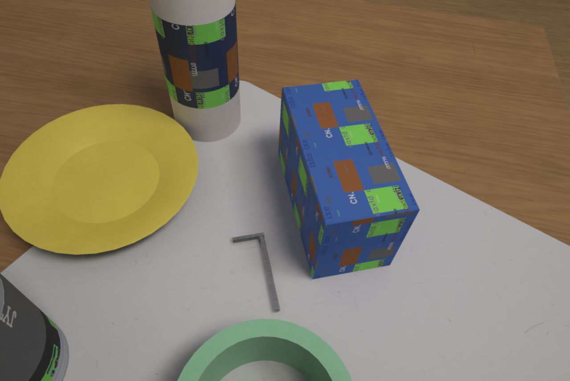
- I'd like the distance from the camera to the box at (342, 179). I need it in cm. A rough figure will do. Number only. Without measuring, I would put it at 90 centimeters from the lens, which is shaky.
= 27
